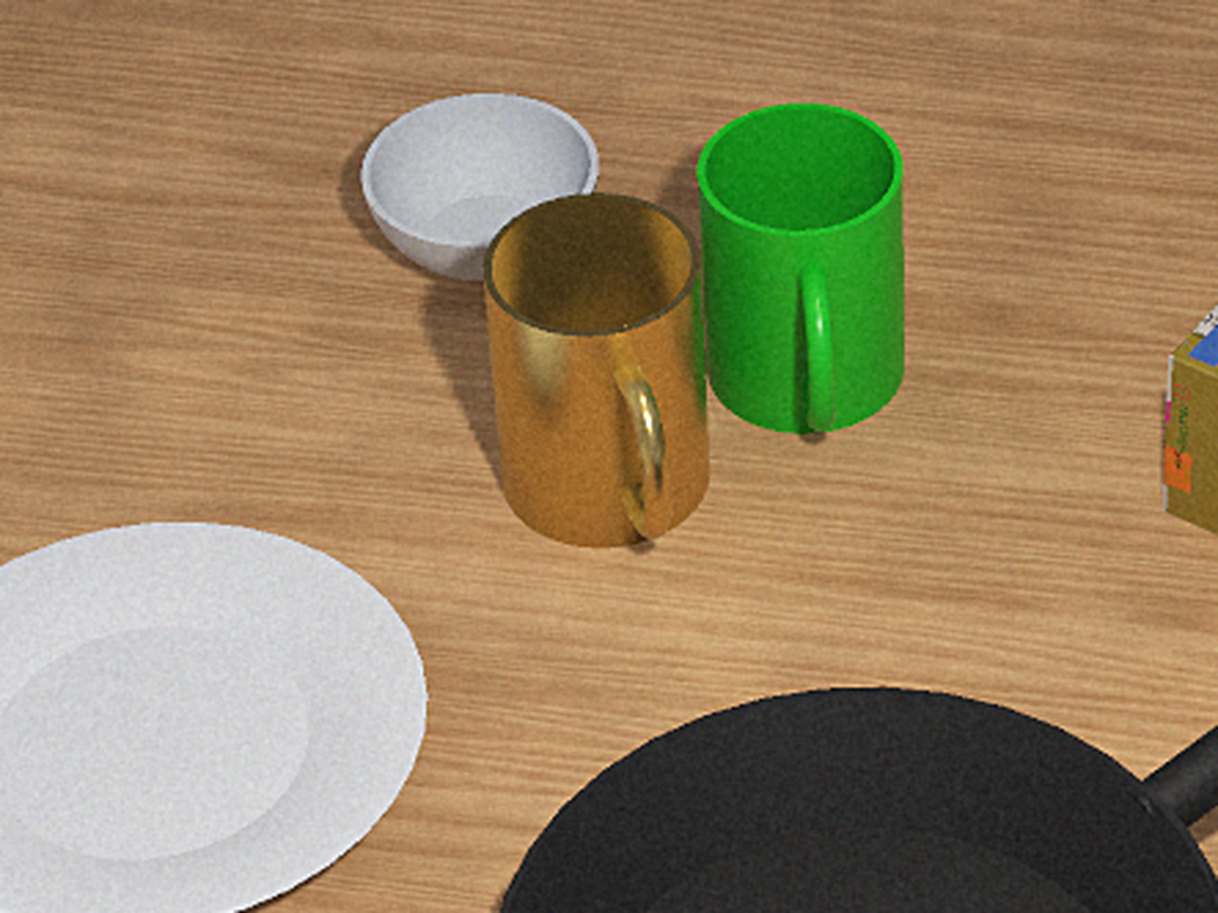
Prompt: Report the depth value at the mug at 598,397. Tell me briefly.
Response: About 1.68 m.

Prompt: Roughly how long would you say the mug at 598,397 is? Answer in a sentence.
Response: That's around 0.13 m.

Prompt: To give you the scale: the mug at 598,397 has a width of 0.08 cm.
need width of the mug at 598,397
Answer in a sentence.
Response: I think there's been a mix-up: it looks like 0.08 m, not 0.08 cm.

